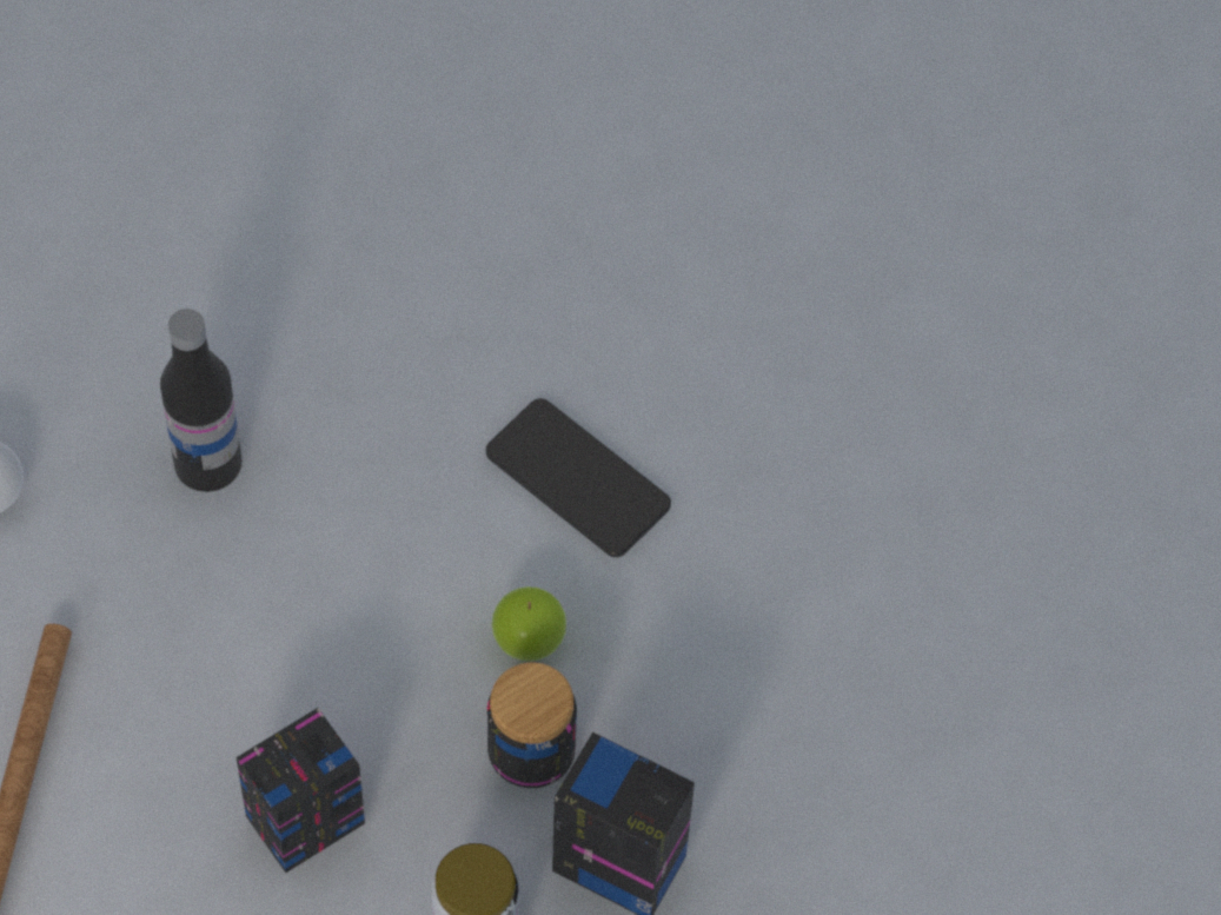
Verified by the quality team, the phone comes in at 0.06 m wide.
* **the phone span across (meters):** 0.06
